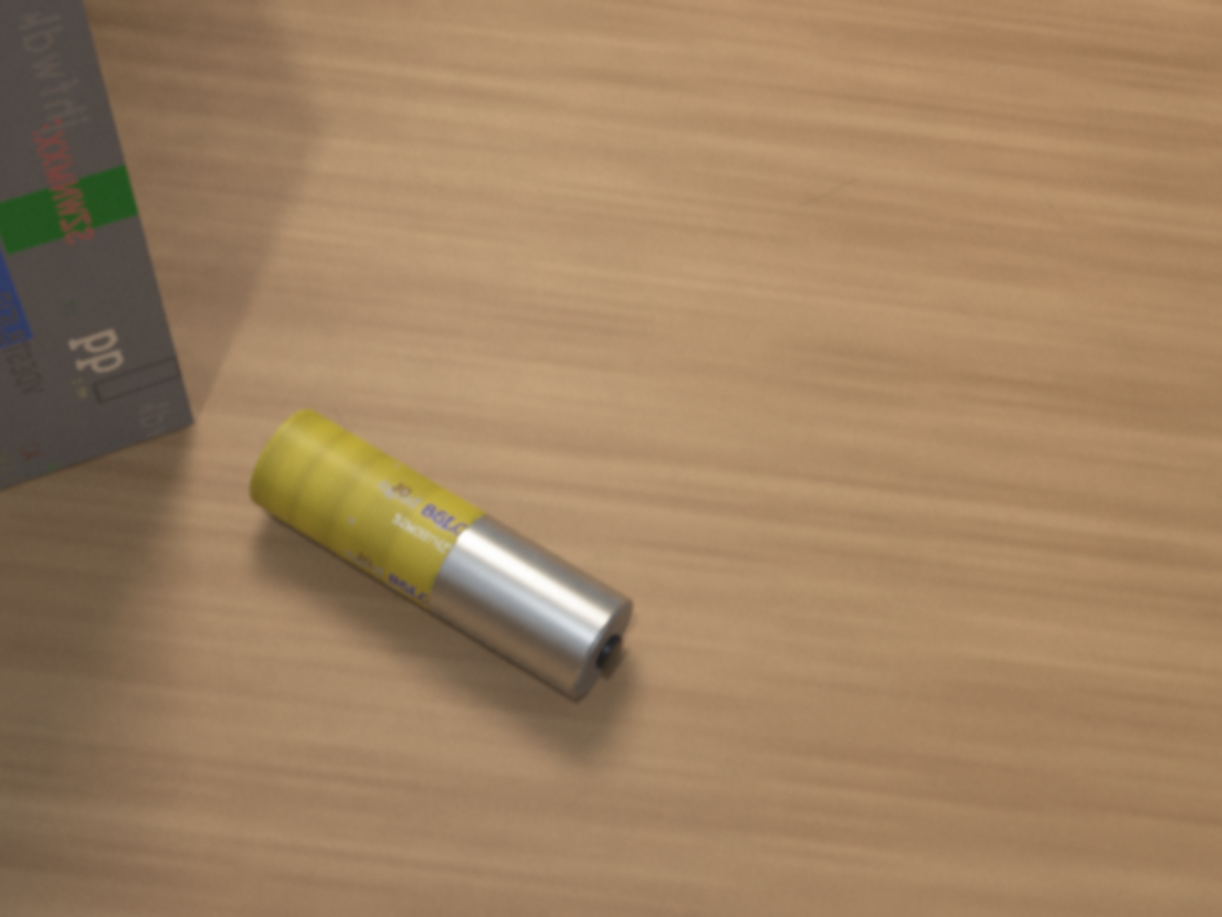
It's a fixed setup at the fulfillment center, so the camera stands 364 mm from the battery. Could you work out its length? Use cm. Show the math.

Distance from the camera = 36.4 cm (as stated)
Opposite edges: (265, 446), (615, 656)
Span in pixels = √((615 - 265)² + (656 - 446)²) = 408 px
Focal length ≈ 2120 px
Physical span = distance from the camera · span in pixels / focal length = 36.4 · 408 / 2120 = 7.0 cm
